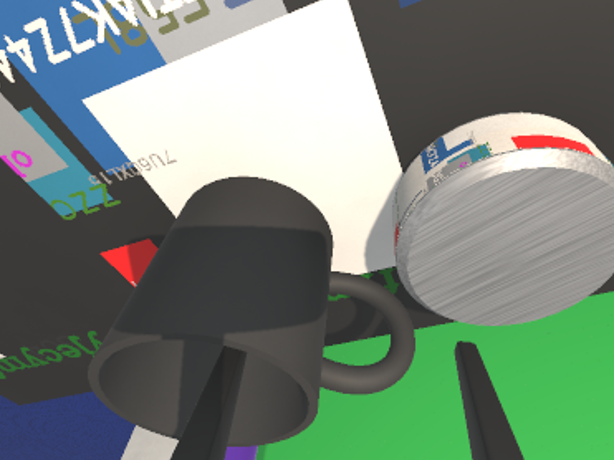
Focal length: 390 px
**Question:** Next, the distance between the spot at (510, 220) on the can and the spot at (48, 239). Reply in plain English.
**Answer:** 20.6 cm

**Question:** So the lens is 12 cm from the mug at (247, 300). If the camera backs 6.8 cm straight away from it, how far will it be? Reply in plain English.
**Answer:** That would be 18.8 cm.

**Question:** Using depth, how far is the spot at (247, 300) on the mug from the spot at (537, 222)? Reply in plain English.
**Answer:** 9.7 cm

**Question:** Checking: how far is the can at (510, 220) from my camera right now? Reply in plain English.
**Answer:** 12.5 cm.

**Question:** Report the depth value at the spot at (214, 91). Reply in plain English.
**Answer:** The camera is 14.8 cm from the spot at (214, 91).

